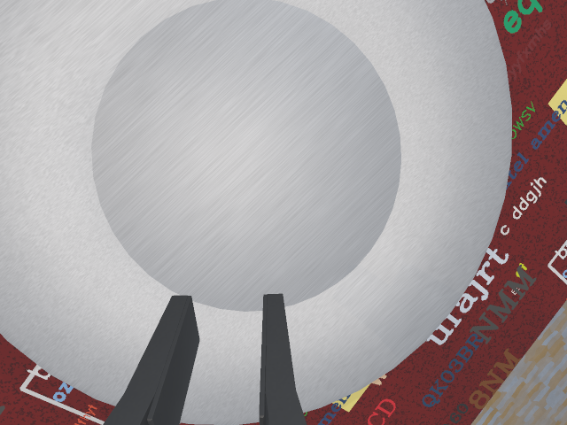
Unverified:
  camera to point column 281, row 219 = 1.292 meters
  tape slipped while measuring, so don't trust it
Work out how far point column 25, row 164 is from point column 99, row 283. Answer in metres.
0.06 meters
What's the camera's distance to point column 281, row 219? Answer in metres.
0.161 meters
